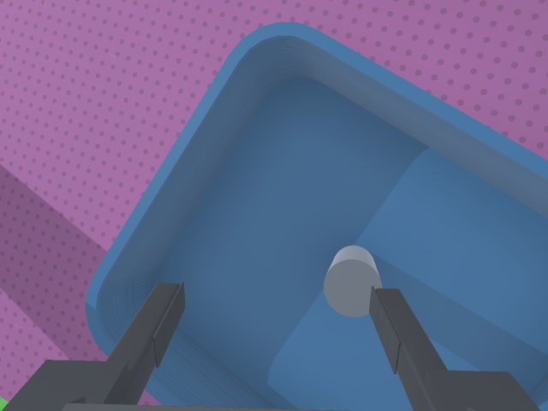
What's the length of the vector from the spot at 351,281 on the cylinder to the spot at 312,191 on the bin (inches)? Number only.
3.3

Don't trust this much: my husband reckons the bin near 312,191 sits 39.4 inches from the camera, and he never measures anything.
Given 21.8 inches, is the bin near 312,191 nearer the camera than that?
yep

